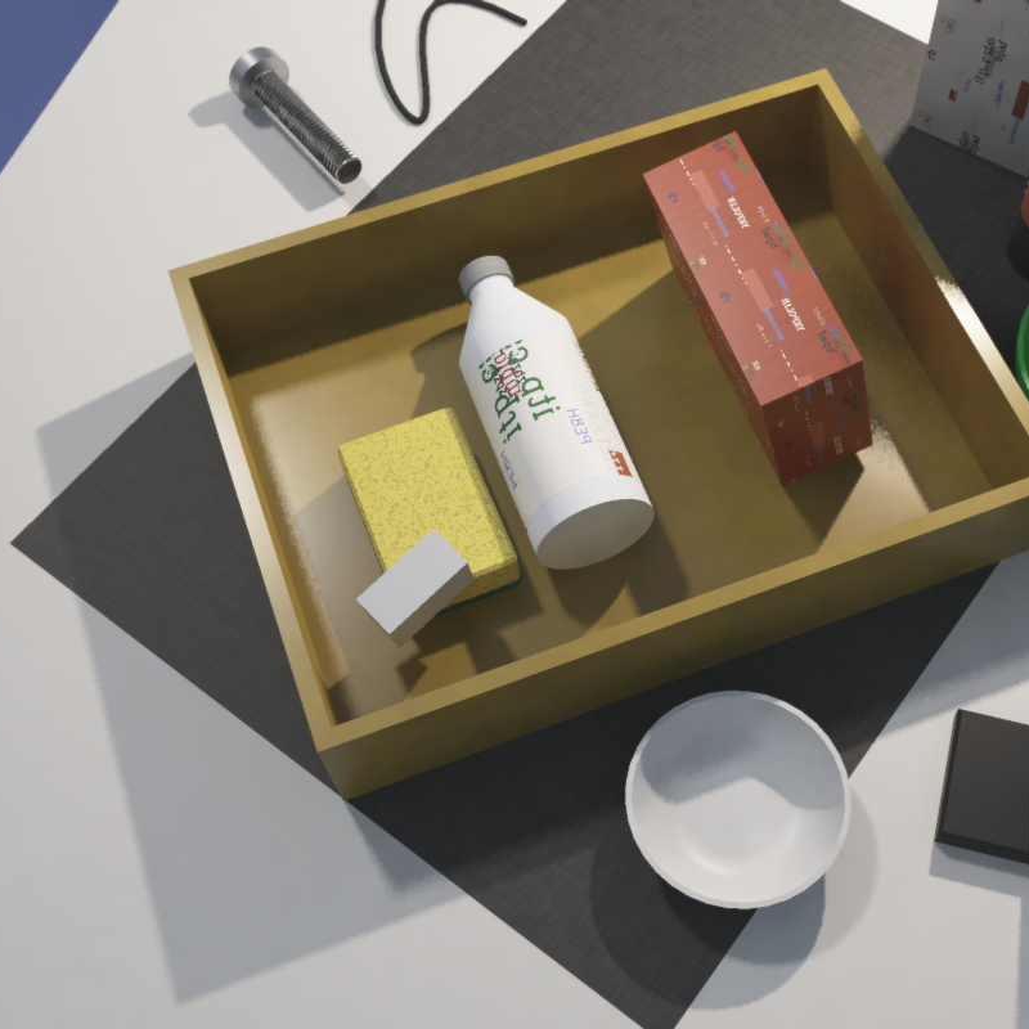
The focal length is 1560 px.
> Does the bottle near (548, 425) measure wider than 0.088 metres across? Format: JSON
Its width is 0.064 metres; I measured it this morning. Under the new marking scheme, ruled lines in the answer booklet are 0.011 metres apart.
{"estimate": false}
